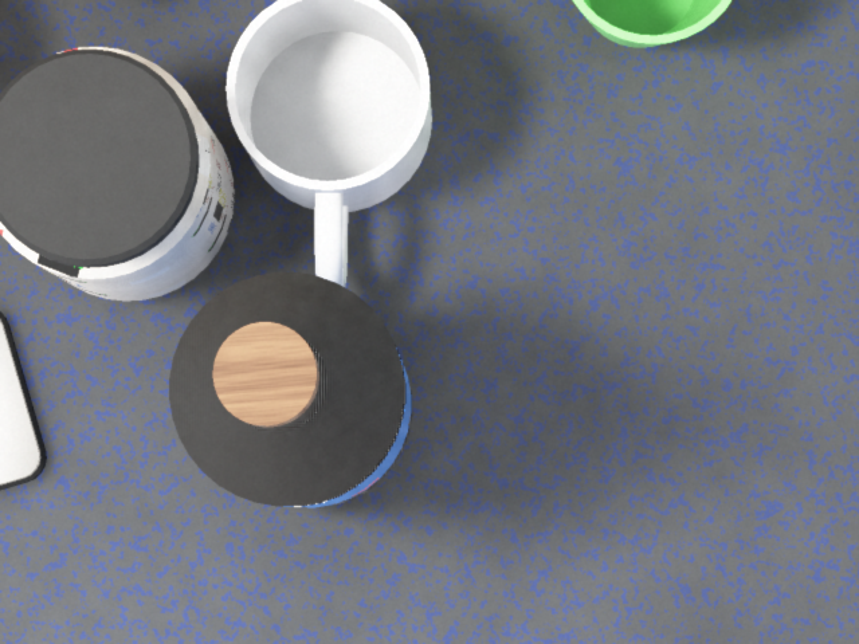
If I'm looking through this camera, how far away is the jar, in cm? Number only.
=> 112
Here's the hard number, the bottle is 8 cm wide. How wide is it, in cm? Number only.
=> 8
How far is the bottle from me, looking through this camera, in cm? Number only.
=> 94
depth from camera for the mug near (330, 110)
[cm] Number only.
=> 124
